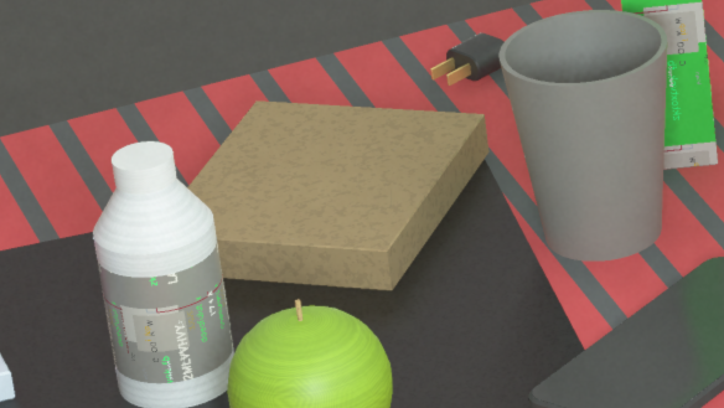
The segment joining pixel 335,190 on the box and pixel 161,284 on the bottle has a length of 0.19 m.
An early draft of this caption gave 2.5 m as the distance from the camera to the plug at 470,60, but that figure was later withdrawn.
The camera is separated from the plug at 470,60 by 2.68 m.
